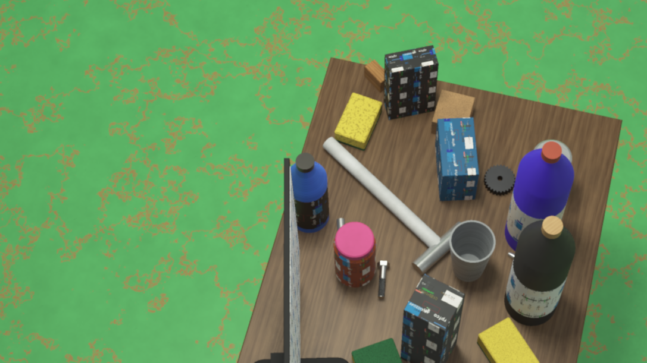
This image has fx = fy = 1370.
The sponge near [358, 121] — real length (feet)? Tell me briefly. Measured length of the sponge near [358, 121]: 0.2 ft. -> The overall length of the sponge near [358, 121] works out to 0.2 ft.
